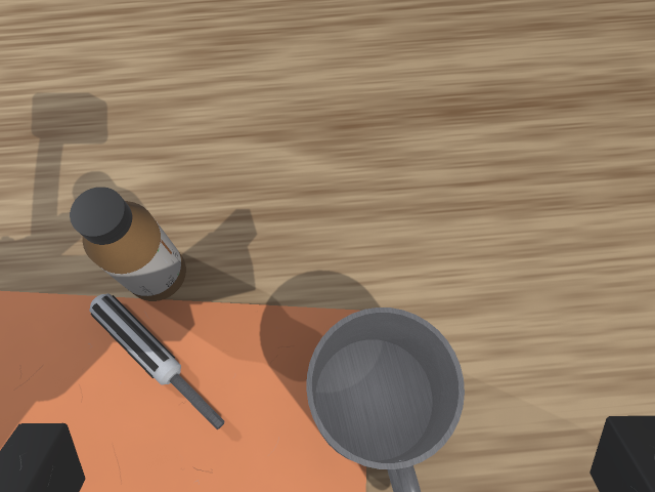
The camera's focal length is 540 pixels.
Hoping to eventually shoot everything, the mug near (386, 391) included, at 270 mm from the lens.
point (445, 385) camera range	323 mm
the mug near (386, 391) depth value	367 mm
